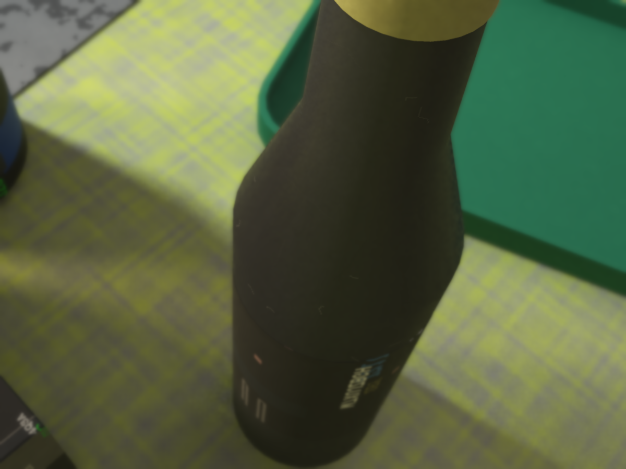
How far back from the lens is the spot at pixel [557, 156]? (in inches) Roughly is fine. 15
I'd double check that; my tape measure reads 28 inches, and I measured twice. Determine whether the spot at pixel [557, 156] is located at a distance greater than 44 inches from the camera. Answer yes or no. No
